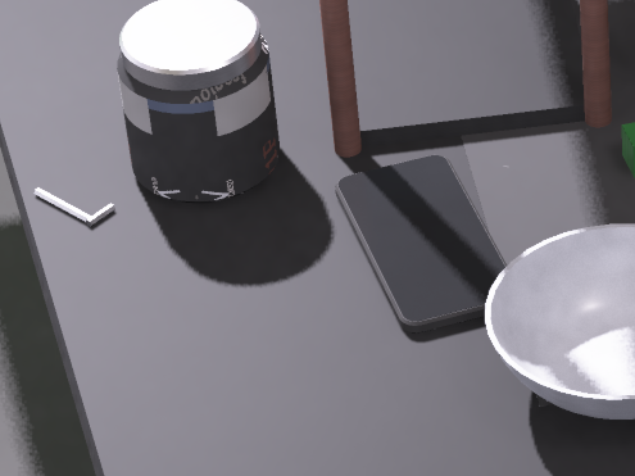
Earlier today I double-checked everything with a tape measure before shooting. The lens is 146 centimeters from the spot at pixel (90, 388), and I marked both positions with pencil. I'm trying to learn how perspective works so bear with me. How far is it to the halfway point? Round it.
73 centimeters
